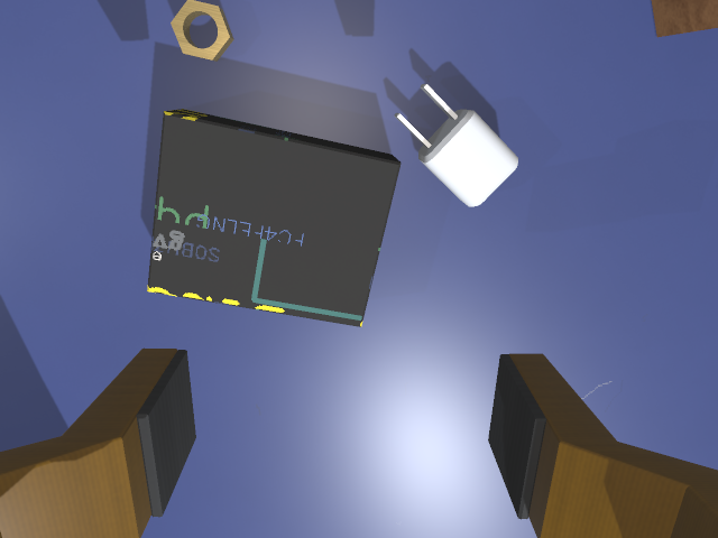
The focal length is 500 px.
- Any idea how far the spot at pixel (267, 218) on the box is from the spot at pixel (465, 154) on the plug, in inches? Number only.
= 2.7
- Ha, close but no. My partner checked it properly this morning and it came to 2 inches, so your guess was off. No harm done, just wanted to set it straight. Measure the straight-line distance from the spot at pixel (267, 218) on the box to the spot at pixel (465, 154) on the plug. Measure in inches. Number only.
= 2
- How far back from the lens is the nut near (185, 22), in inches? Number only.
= 4.7
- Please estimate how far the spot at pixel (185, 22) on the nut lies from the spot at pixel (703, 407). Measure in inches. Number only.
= 7.9
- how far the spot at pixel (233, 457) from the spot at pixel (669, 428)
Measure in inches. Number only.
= 5.9
